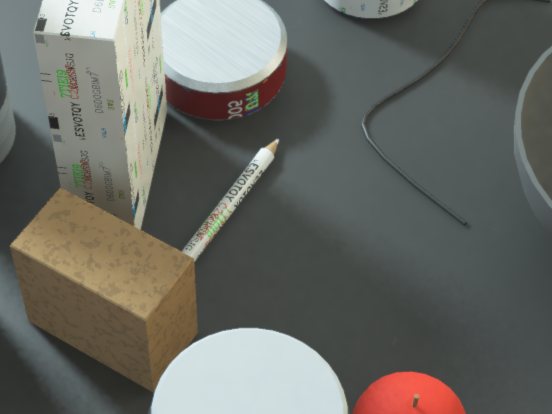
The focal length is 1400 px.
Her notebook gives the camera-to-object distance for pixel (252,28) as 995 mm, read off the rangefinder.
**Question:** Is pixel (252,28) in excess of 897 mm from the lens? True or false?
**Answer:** true

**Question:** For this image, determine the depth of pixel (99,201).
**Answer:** 896 mm

